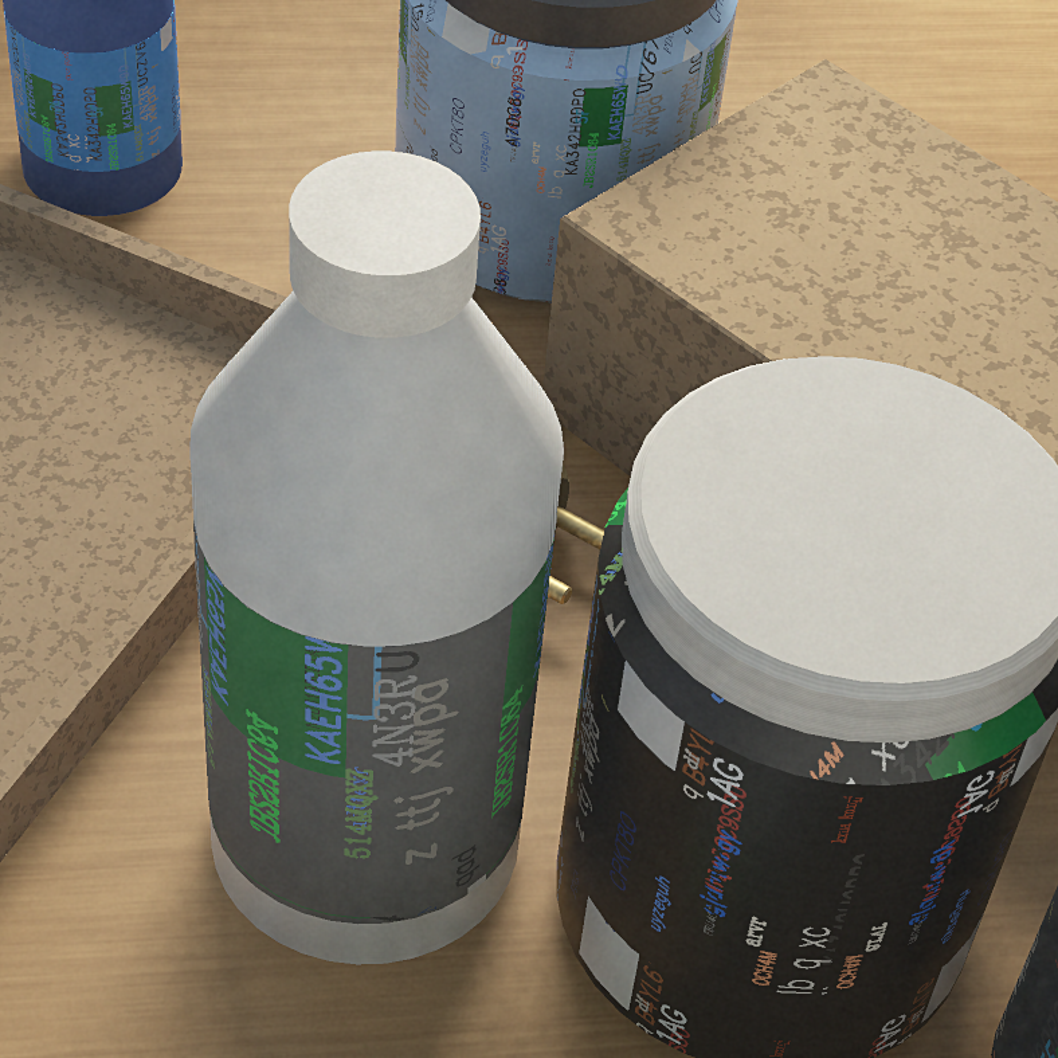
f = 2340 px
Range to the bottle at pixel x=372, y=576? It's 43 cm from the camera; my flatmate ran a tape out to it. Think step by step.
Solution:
Depth = 43.0 cm (as stated)
There's nothing to calculate: the depth is 43.0 cm.
